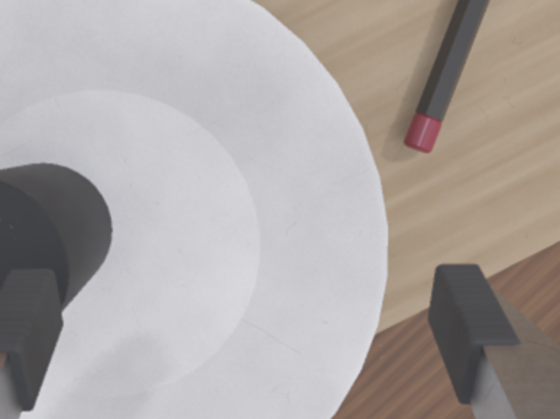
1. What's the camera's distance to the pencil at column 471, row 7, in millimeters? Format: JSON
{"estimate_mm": 229}
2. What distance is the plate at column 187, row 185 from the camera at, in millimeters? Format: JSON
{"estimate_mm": 233}
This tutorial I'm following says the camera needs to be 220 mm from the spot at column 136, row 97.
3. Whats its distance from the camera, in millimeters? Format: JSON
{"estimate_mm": 228}
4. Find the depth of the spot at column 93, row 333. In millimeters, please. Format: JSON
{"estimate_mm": 236}
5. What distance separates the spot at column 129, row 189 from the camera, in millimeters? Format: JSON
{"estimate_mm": 231}
